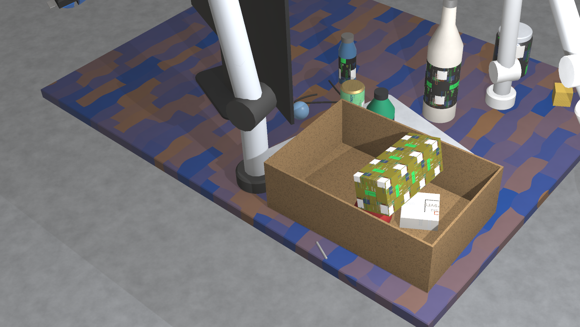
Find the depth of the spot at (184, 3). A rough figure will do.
4.1 m.
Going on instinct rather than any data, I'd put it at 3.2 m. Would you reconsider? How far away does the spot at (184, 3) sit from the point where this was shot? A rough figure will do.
4.1 m.
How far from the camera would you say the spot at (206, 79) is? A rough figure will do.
1.9 m.
